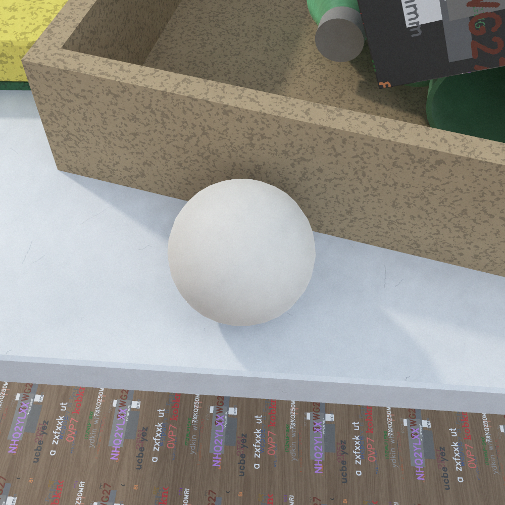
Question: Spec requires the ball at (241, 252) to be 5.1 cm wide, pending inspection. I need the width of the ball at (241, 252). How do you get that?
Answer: Depth ≈ 25.7 cm
Opposite edges: (169, 266), (313, 237)
Span in the image = √((313 − 169)² + (266 − 237)²) = 147 px
Focal length ≈ 600 px
Real span = depth × span in the image / focal length = 25.7 × 147 / 600 = 6.3 cm
